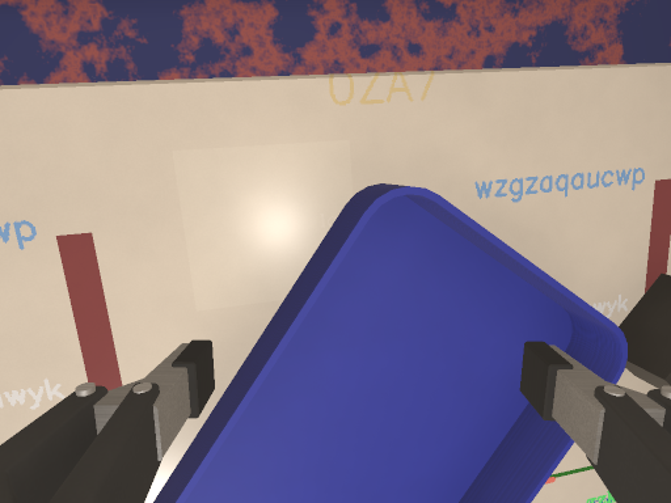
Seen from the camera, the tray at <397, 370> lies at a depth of 9.1 inches.
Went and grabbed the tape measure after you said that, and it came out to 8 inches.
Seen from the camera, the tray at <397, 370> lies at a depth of 8 inches.
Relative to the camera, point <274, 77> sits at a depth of 6.7 inches.
